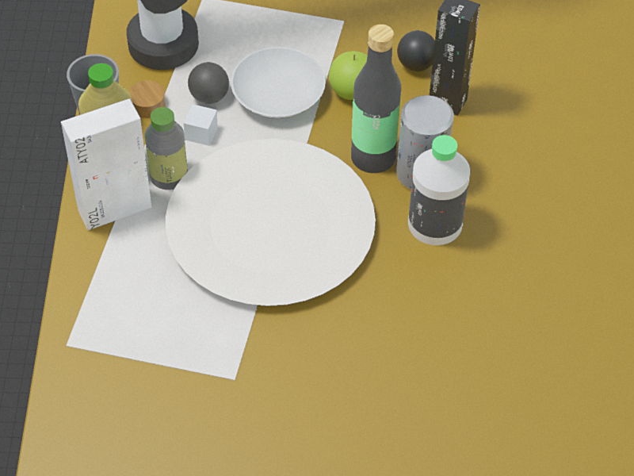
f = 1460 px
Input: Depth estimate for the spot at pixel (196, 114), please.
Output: roughly 1.95 m
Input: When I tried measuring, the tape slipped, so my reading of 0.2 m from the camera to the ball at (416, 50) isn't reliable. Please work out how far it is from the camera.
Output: roughly 2.01 m
